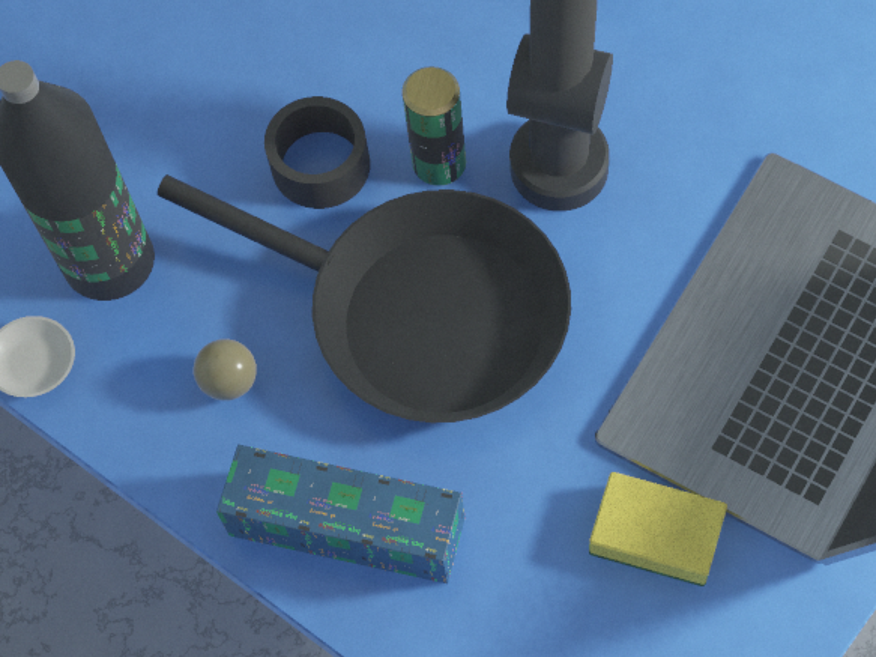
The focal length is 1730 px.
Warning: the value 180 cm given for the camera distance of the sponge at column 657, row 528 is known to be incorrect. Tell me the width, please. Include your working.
Distance ≈ 154.3 cm
Endpoints: (645, 570), (668, 488)
Apparent size = sqrt((668 - 645)^2 + (570 - 488)^2) = 85 px
Physical size = distance * apparent size / focal length = 154.3 * 85 / 1730 = 7.6 cm
